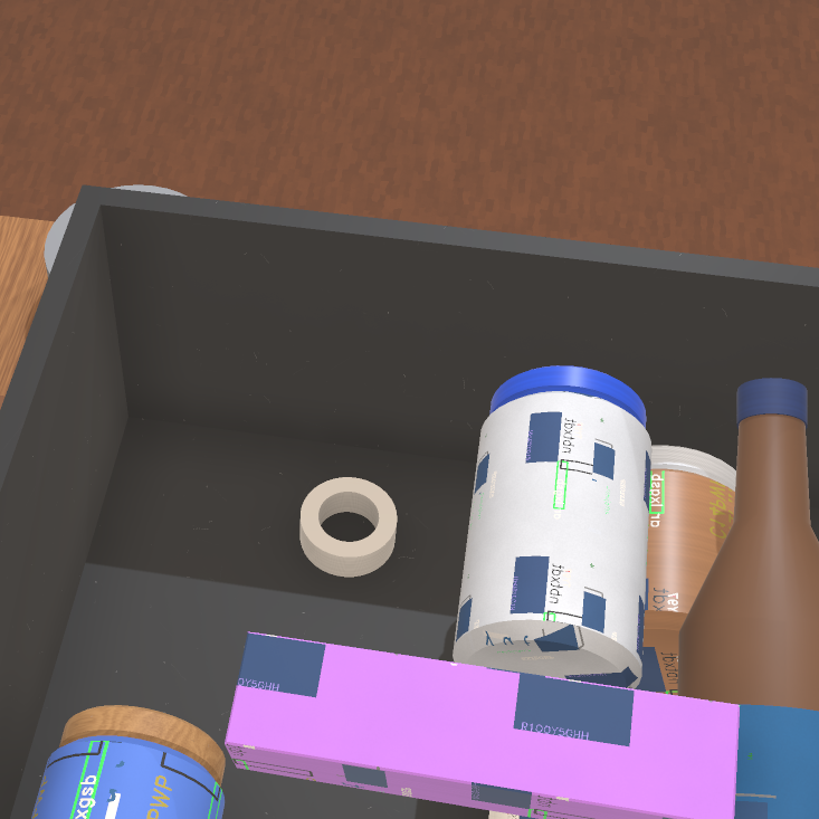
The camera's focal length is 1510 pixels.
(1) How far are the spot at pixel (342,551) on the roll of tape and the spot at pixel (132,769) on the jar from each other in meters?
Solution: 0.188
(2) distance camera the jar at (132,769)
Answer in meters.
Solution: 0.64
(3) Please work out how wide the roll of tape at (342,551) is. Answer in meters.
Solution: 0.05
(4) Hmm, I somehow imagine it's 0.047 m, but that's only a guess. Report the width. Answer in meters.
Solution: 0.05
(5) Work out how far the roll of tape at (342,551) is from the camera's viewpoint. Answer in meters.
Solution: 0.782
